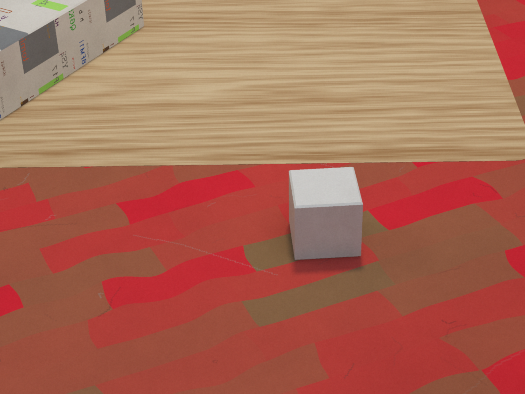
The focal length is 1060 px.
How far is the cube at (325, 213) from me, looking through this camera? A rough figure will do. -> Maybe 43 cm.
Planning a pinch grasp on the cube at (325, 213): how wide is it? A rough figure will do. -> My estimate is 3 cm.
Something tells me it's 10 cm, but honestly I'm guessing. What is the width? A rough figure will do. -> It's about 3 cm across.
